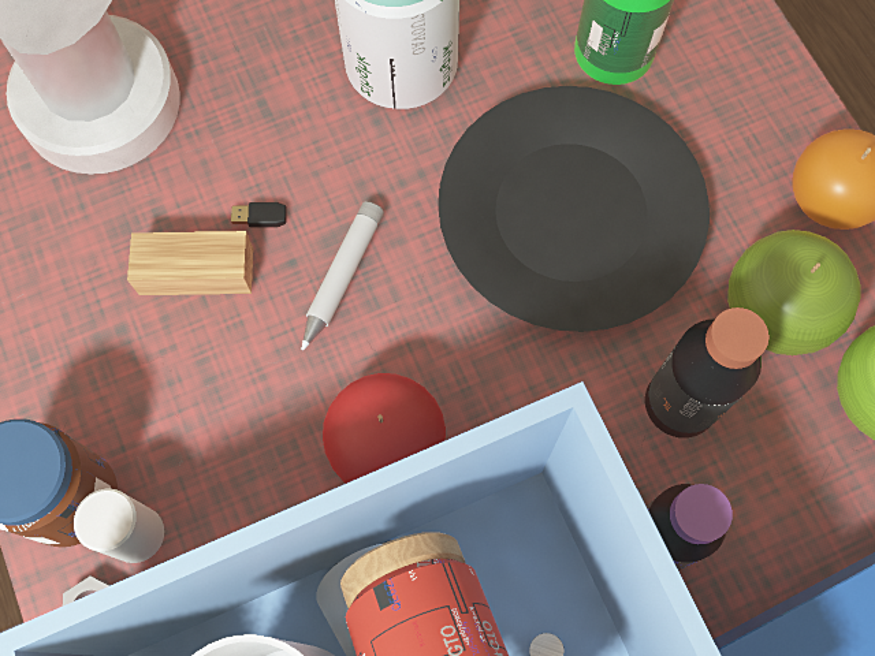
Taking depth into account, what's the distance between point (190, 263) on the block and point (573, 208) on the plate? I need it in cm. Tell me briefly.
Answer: It's about 26.4cm.
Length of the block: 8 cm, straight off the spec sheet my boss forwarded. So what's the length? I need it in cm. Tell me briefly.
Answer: It's 8cm long.
